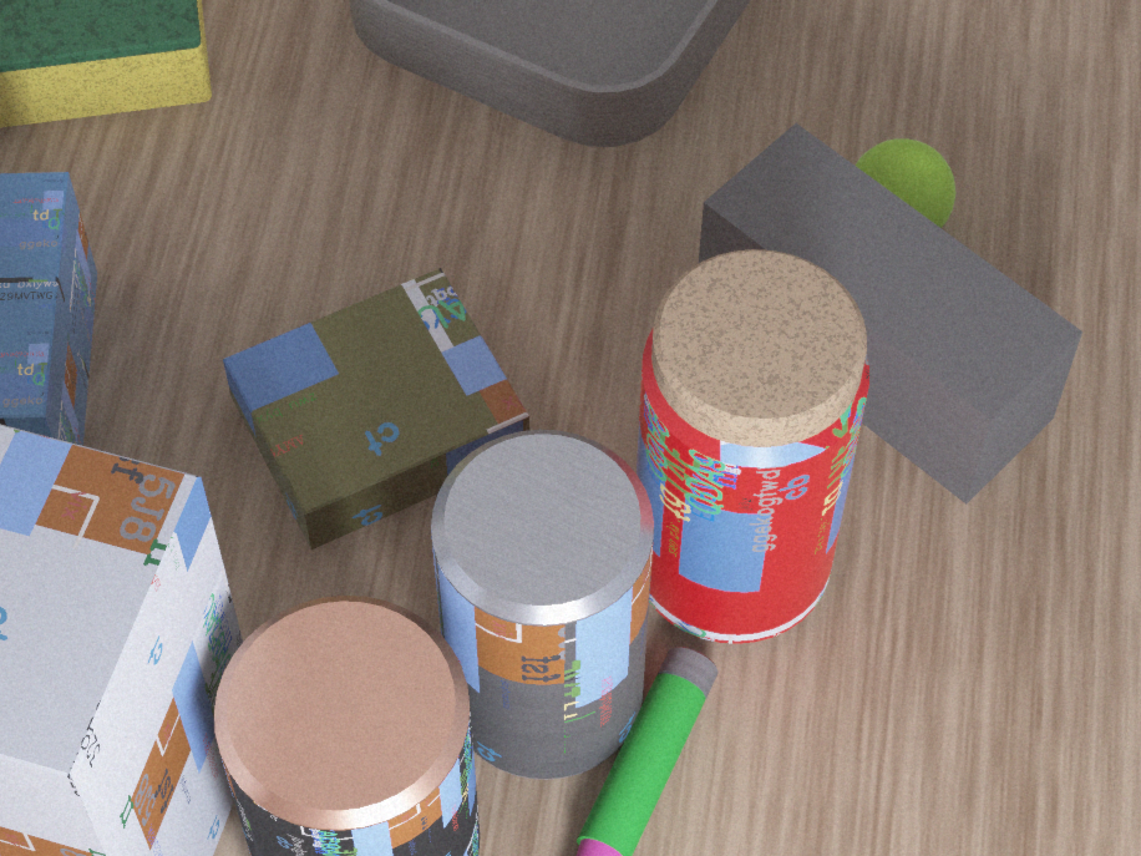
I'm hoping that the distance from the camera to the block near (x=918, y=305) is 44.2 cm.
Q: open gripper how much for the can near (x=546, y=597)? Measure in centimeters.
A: I'd say 6.3 cm.
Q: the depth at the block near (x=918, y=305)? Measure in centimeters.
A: Close to 82.4 cm.
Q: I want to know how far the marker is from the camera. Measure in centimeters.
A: 78 cm from the camera.
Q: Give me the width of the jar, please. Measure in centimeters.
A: About 6.7 cm.
